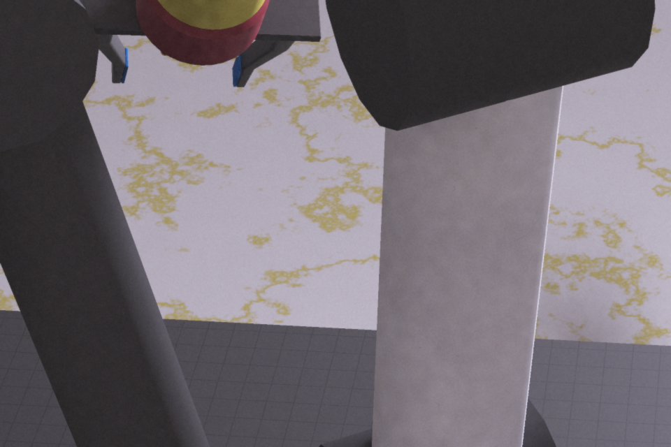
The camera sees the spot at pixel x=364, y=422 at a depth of 51 inches.
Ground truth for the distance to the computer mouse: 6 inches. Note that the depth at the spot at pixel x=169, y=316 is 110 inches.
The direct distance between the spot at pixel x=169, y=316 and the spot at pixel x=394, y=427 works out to 75 inches.
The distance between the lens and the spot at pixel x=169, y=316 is 110 inches.
